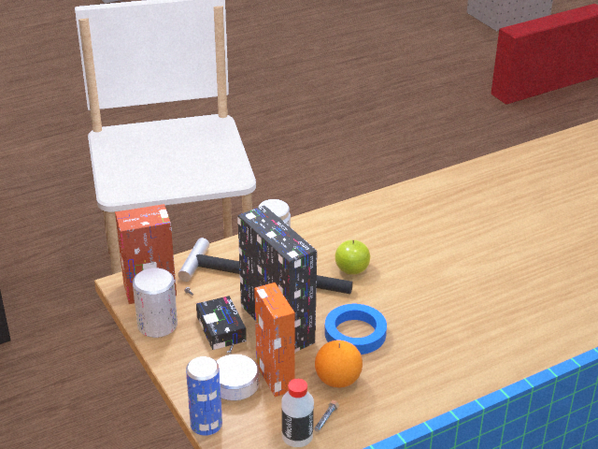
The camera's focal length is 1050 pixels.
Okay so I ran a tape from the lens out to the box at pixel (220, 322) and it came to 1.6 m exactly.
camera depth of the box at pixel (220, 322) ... 1.6 m
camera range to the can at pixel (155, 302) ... 1.57 m
